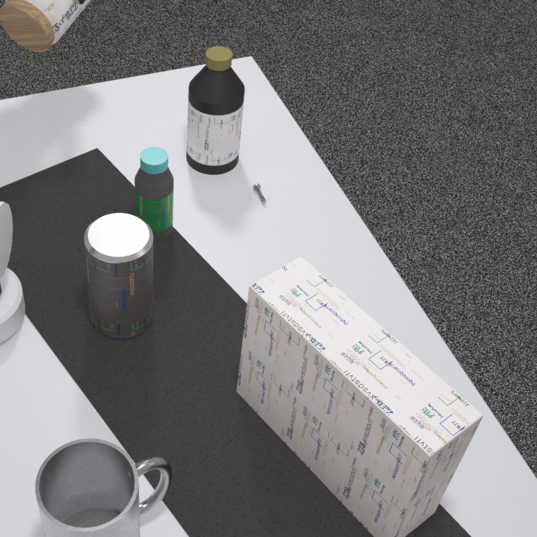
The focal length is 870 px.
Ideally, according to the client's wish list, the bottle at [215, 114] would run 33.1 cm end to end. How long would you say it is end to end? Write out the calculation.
Depth ≈ 102.9 cm
Endpoints: (212, 174), (218, 46)
Size in pixels = √((218 − 212)² + (174 − 46)²) = 128 px
Real size = depth × size in pixels ÷ focal length = 102.9 × 128 ÷ 870 = 15.1 cm
